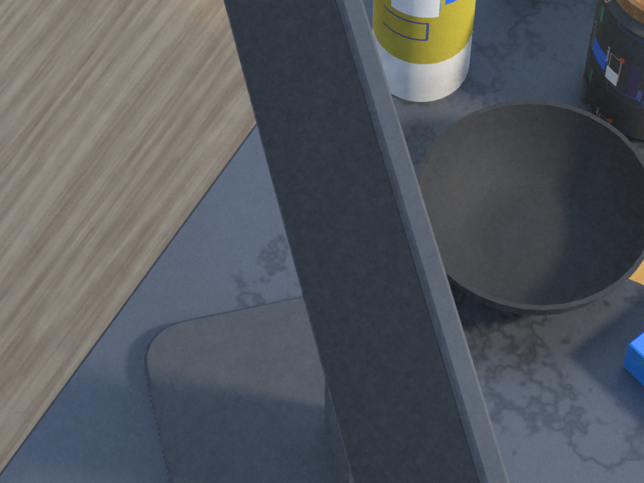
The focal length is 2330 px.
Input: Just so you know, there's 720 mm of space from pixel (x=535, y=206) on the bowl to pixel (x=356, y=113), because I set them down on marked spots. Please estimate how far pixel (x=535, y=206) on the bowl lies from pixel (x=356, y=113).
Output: 720 mm
